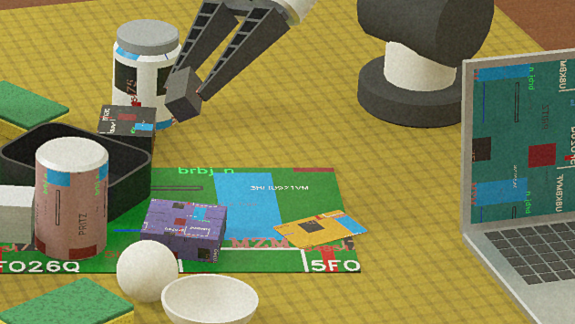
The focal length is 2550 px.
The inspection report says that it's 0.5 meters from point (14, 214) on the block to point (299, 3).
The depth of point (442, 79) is 4 meters.
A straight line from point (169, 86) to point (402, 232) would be 0.4 meters long.
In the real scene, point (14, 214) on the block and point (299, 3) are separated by 0.5 meters, point to point.
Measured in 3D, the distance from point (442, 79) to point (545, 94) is 0.38 meters.
